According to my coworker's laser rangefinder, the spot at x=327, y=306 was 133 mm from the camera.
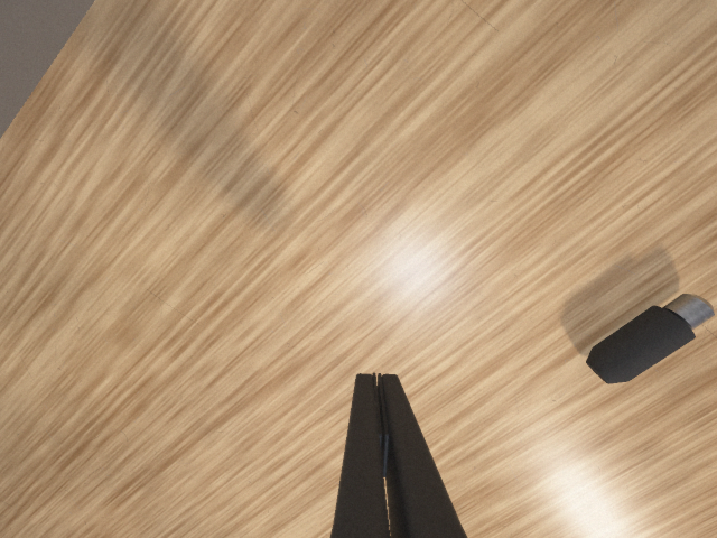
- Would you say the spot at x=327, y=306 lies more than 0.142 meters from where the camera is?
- No.
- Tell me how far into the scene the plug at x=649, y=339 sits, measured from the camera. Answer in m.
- 0.115 meters.
